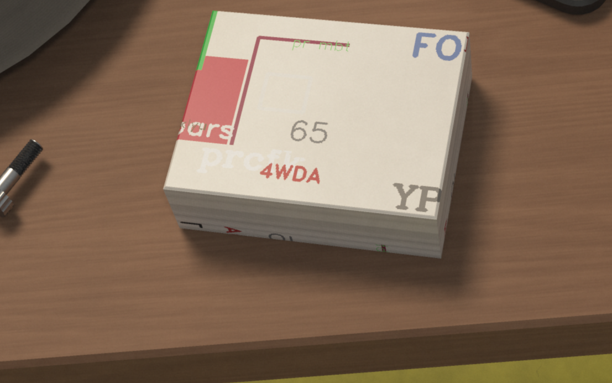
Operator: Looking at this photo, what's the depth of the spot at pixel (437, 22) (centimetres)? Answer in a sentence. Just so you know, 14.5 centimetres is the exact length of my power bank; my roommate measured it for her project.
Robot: It's roughly 54.1 centimetres from the lens.
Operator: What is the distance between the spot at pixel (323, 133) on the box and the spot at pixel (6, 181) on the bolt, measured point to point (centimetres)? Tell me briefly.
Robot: Estimated: 11.4 centimetres.
